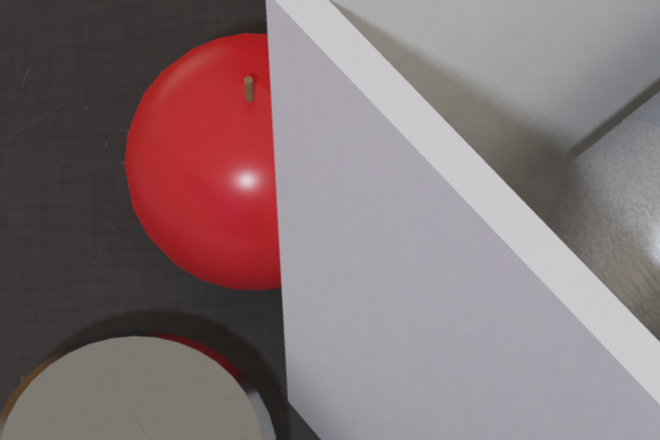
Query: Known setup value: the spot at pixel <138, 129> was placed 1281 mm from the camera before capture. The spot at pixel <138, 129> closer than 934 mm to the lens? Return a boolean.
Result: false
